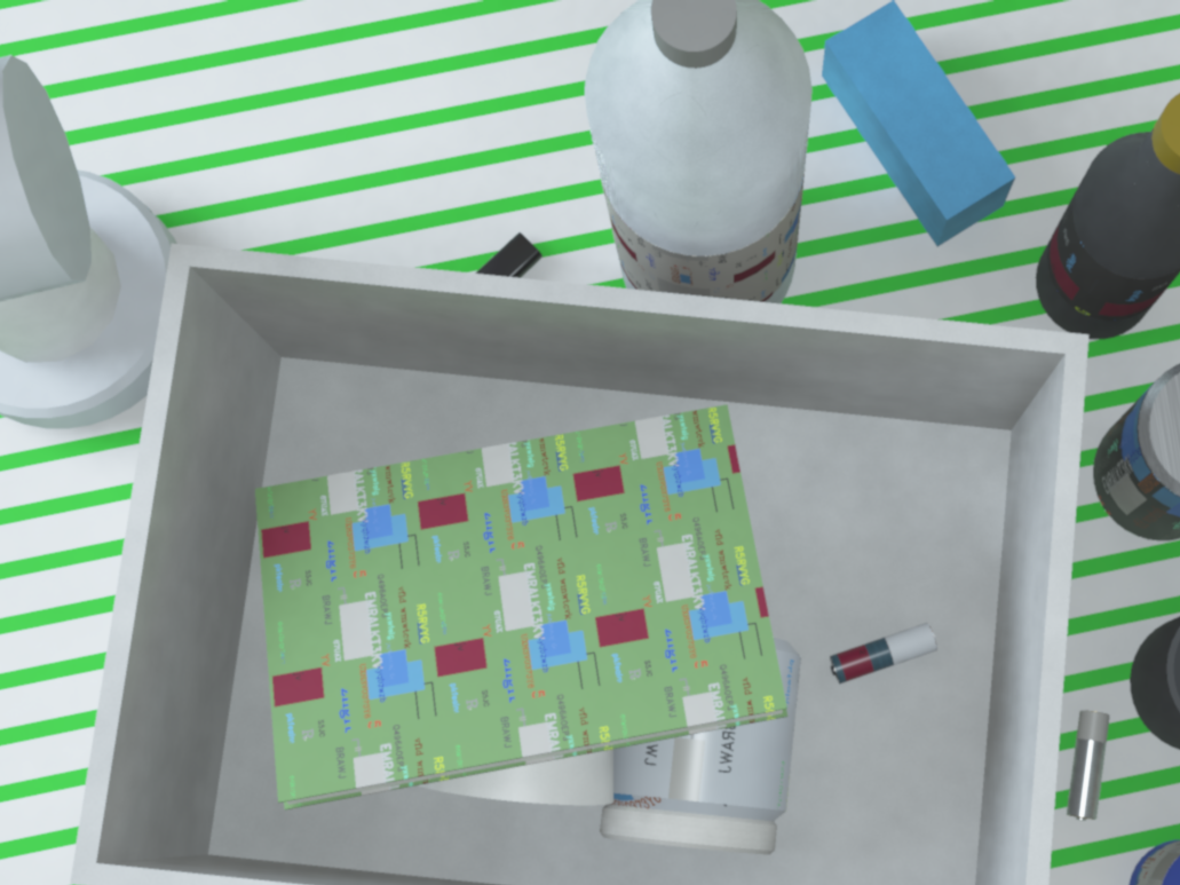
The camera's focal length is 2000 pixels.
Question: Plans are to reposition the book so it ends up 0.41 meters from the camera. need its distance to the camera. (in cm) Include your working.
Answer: Actual span ≈ 20.5 cm
Opposite edges: (266, 649), (757, 559)
Apparent span = √((757 − 266)² + (649 − 559)²) = 499 px
Distance from the camera = focal length × actual span ÷ apparent span = 2000 × 20.5 ÷ 499 = 82.2 cm
